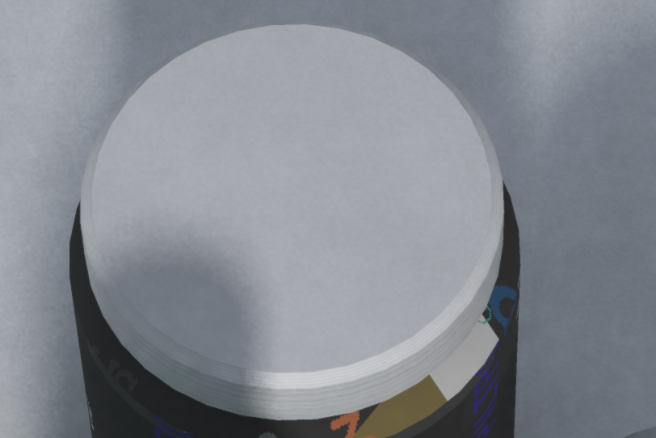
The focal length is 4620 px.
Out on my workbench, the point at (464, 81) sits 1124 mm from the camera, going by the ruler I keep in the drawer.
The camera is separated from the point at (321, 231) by 951 mm.
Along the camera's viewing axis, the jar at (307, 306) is 943 mm out.
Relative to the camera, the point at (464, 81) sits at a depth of 1124 mm.
